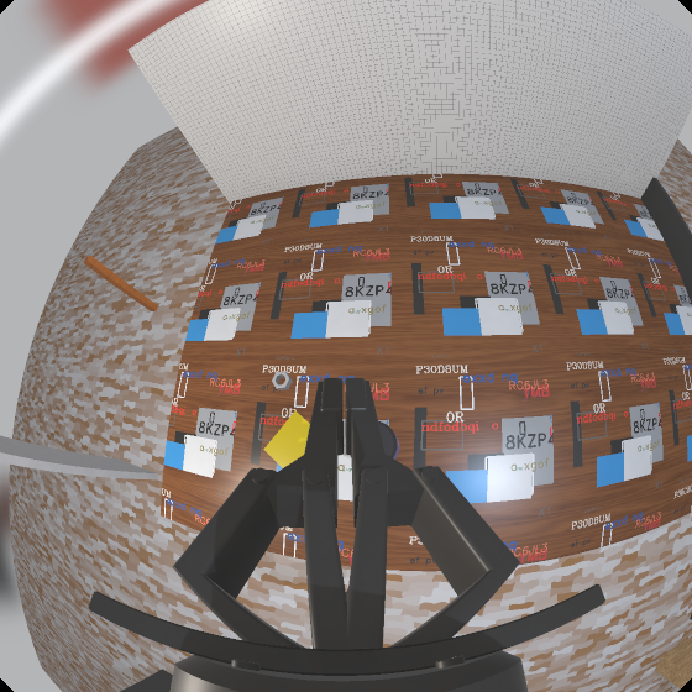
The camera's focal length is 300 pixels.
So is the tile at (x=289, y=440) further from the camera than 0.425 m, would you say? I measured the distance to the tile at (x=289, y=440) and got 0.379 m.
No.
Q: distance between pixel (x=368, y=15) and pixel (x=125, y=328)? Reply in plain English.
The segment joining pixel (x=368, y=15) and pixel (x=125, y=328) has a length of 1.735 m.
